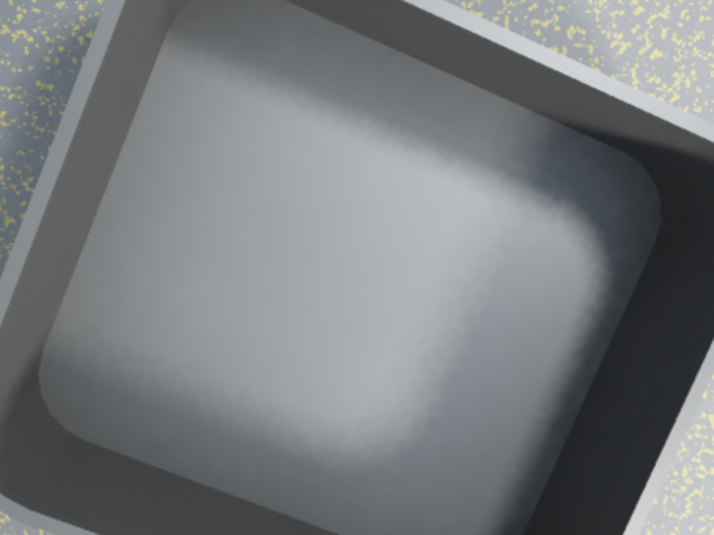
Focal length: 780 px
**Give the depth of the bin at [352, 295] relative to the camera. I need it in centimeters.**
Looks like 30.2 centimetres.

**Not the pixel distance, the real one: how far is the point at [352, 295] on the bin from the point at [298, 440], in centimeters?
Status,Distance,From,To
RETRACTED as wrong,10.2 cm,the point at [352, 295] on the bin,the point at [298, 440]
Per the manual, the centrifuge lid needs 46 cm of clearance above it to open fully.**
6.1 centimetres or so.

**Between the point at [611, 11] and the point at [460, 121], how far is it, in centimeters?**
roughly 7.2 centimetres

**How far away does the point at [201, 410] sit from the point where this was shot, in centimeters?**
30.2 centimetres from the camera.

